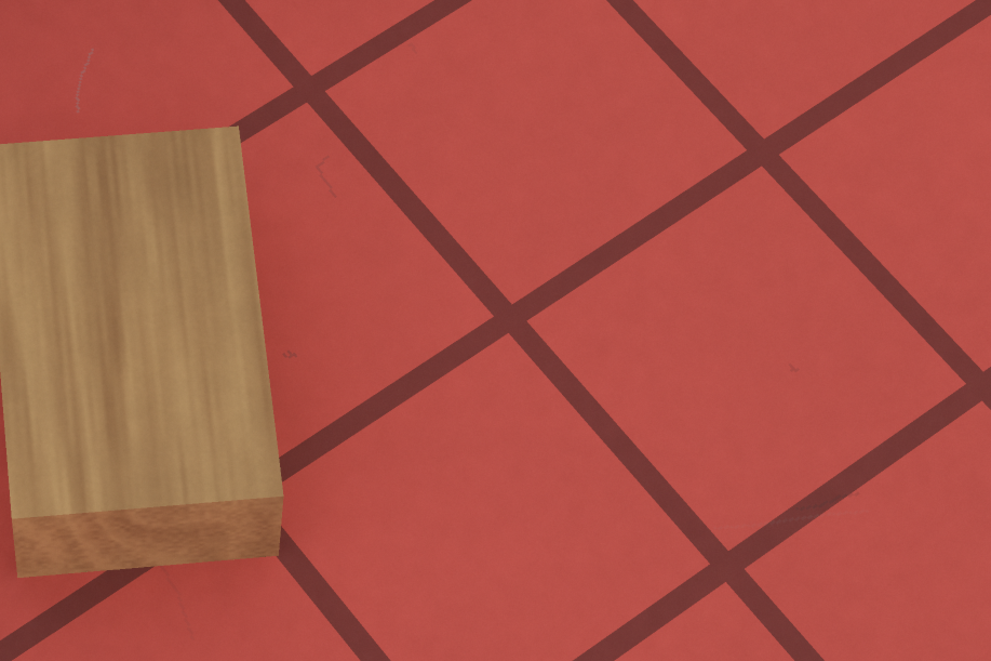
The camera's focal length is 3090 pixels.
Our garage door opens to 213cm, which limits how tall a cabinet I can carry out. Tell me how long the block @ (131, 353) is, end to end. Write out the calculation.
Distance ≈ 44.9 cm
Edge pixels: (118, 135), (152, 566)
Apparent size = √((152 − 118)² + (566 − 135)²) = 432 px
Real size = distance × apparent size ÷ focal length = 44.9 × 432 ÷ 3090 = 6.3 cm
